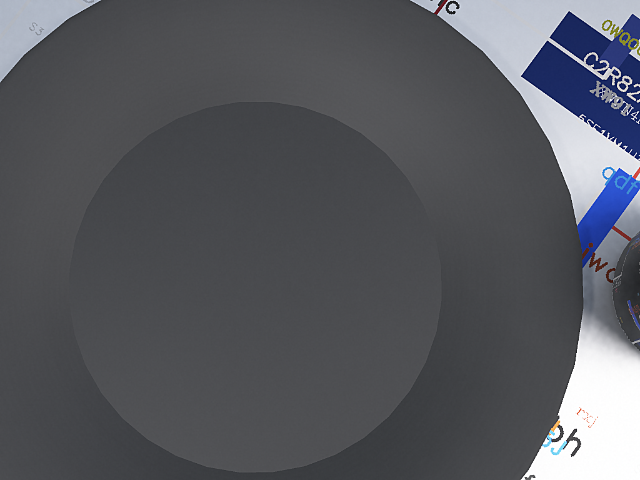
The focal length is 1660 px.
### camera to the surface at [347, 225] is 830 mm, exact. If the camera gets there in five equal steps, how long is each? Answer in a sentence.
Going by the figure you gave, it's 166 mm.

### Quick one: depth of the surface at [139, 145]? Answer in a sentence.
That's 835 mm.

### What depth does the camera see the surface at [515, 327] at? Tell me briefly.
813 mm.

